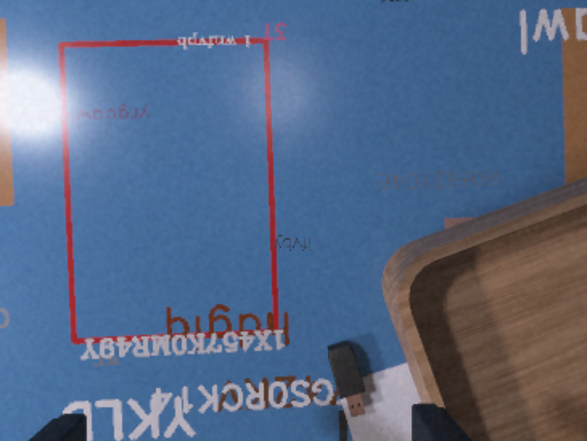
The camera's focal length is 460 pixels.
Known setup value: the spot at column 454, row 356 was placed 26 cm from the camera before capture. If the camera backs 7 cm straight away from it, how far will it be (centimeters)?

33

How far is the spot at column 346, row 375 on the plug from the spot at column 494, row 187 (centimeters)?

13

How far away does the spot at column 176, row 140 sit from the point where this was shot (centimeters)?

25

